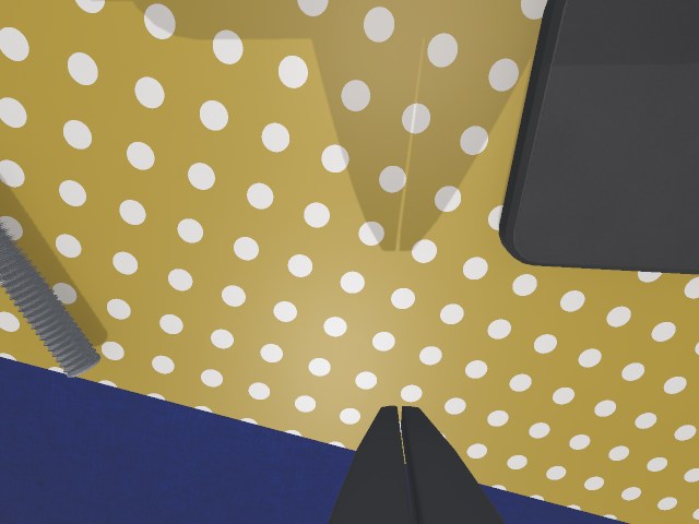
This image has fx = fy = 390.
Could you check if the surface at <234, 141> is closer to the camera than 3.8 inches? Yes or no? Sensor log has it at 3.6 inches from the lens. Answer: Yes.
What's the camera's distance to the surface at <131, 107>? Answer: Approx. 3.5 inches.
